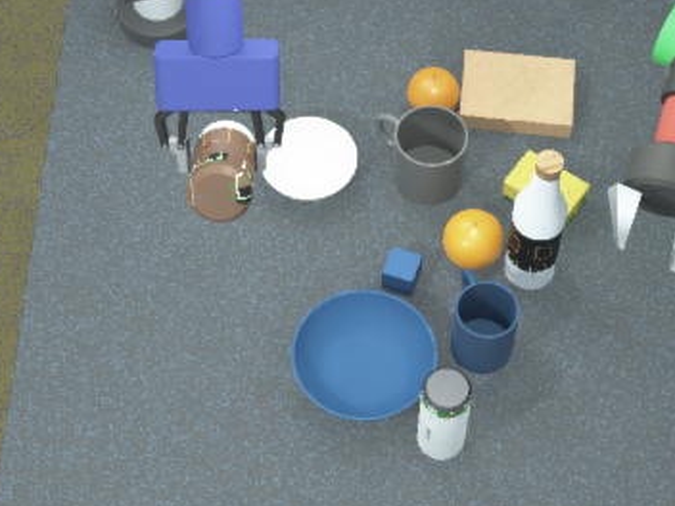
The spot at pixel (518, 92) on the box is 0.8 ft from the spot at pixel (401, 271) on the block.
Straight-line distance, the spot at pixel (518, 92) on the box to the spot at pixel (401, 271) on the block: 0.8 ft.
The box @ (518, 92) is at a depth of 5.6 ft.
